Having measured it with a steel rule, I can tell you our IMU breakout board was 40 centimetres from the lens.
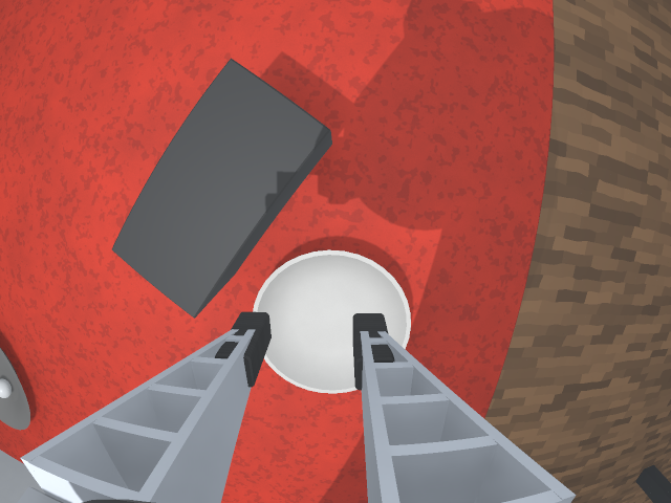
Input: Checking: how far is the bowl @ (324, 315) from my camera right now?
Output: around 24.8 centimetres
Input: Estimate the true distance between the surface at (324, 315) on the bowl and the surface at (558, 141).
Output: around 122.4 centimetres
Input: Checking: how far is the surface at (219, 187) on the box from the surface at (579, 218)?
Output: around 137.7 centimetres
